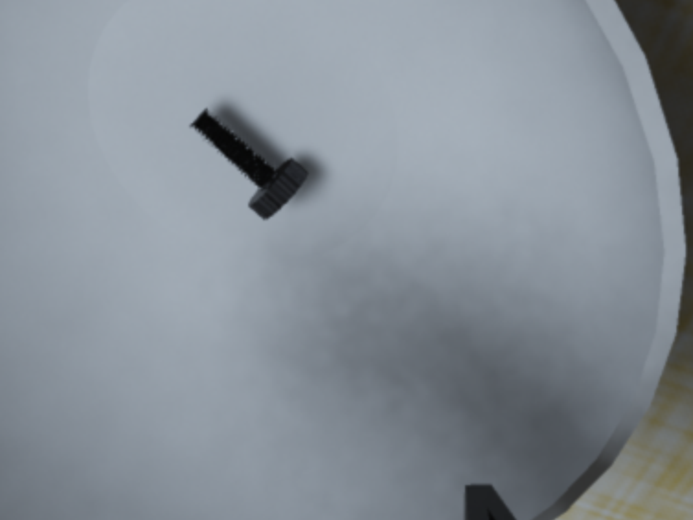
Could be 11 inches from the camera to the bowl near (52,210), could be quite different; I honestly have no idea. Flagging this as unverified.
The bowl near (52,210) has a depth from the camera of 8 inches.
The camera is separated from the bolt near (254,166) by 7.1 inches.
